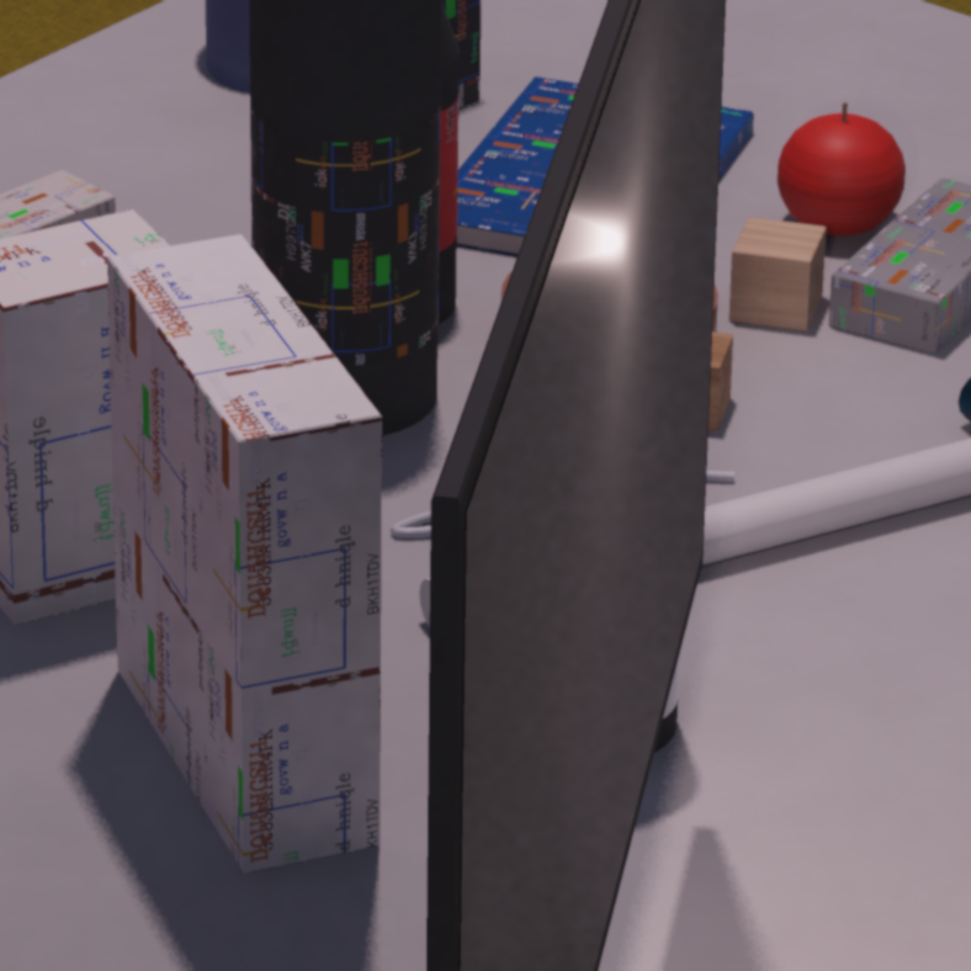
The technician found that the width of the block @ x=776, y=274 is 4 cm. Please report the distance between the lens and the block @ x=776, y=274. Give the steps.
Physical size: about 4.0 cm, as given
Edges: (731, 268), (822, 279)
Size in the image = sqrt((822 - 731)^2 + (279 - 268)^2) = 92 px
Focal length: about 5090 px
Depth = focal length * physical size / size in the image = 5090 * 4.0 / 92 = 221.3 cm
